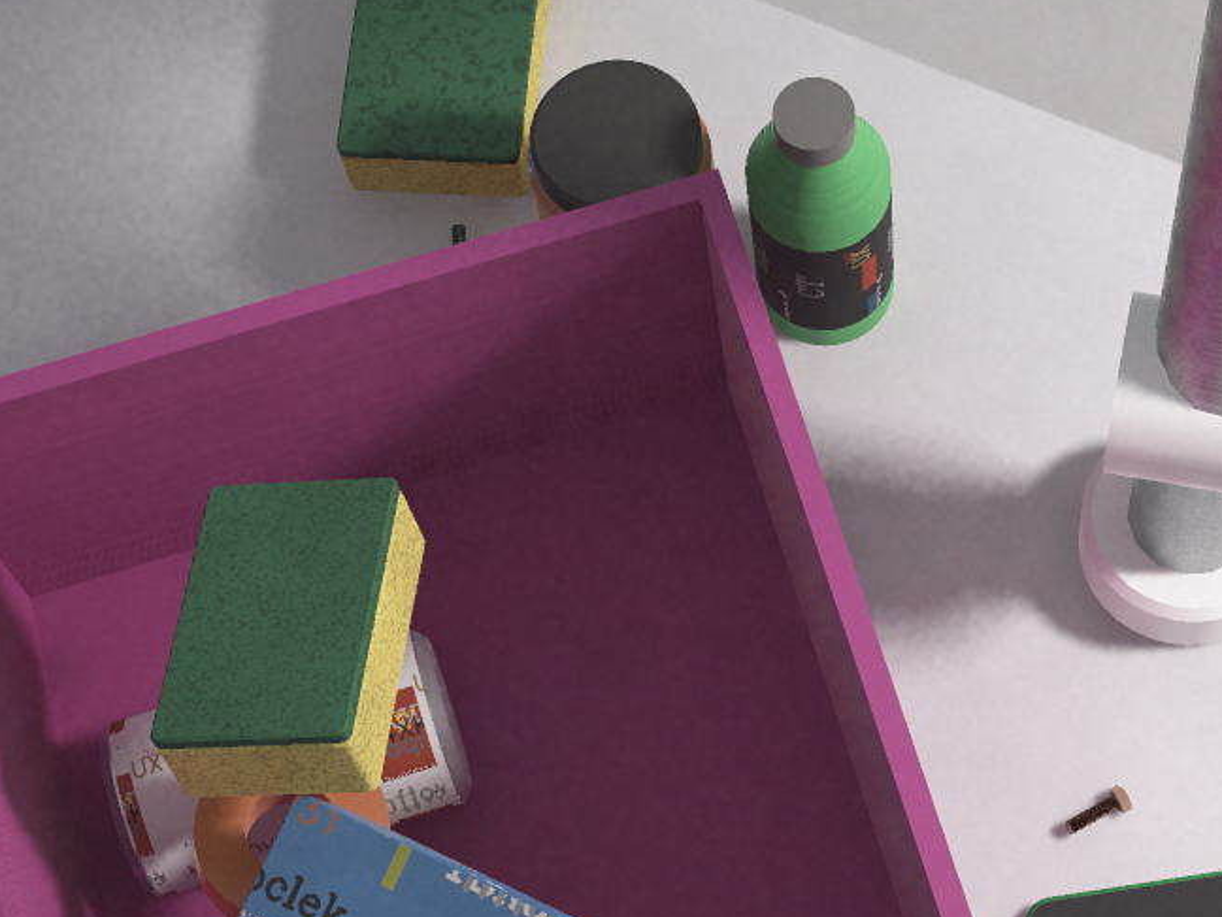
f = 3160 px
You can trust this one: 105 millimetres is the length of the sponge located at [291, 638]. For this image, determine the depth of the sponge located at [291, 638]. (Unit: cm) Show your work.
Real size ≈ 10.5 cm (given)
Edges: (258, 794), (317, 482)
Size in the image = √((317 − 258)² + (794 − 482)²) = 318 px
Distance = focal length × real size ÷ size in the image = 3160 × 10.5 ÷ 318 = 104.3 cm
